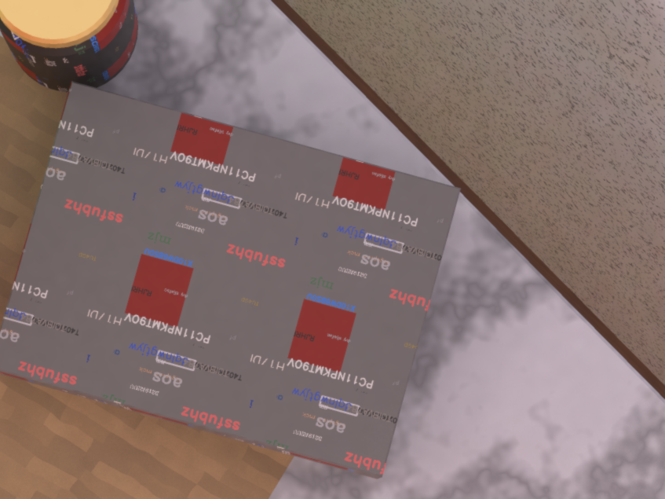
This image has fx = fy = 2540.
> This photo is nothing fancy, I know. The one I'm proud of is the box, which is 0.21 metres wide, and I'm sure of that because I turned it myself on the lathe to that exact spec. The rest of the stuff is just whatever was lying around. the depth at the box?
1.31 metres
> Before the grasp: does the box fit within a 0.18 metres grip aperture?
No
